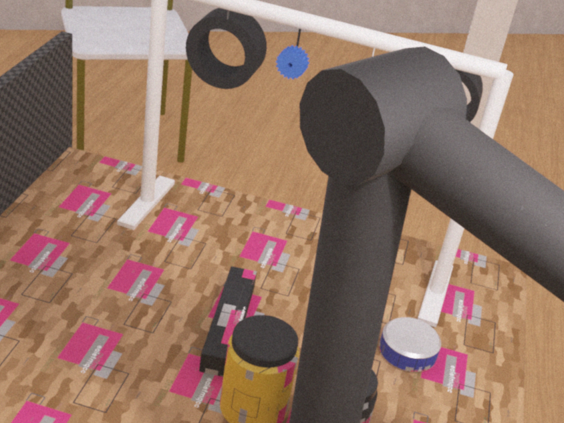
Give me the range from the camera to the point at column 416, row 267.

Estimated at 141.5 cm.

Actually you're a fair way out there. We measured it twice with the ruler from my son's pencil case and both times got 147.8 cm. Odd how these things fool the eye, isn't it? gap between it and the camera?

According to the information above, 147.8 cm.

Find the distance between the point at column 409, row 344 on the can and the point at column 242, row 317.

Straight line: 25.1 cm.

